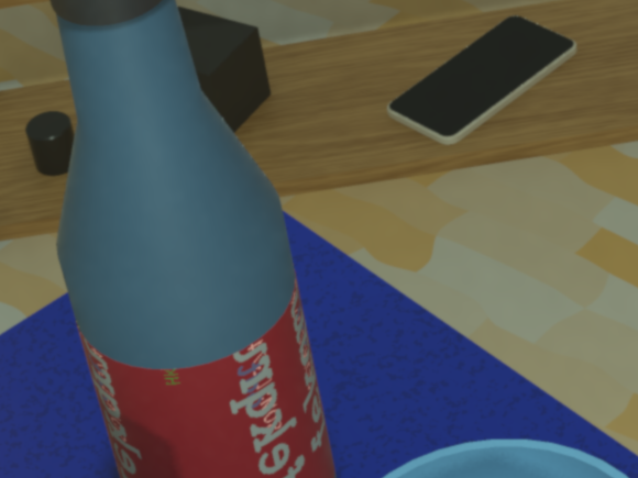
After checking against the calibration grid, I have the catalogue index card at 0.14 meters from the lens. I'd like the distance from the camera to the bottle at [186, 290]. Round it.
0.63 meters
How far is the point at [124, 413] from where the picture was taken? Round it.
0.66 meters
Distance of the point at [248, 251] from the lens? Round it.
0.63 meters
